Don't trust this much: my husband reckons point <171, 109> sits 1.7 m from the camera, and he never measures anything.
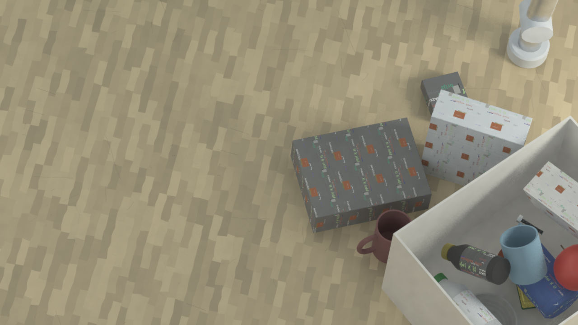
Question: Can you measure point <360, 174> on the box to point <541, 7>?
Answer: about 0.45 m

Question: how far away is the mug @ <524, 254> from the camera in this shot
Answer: about 3.97 m

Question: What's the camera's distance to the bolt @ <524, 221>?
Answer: about 4.04 m

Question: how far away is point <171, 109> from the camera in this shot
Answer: about 4.29 m

